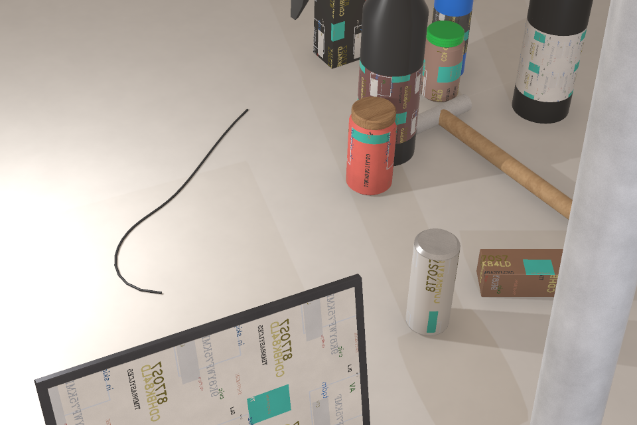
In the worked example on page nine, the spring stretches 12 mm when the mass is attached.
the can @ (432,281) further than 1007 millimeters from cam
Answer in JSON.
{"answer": true}
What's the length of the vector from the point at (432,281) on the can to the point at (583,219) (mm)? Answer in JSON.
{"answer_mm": 449}
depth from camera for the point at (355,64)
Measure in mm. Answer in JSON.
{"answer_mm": 1719}
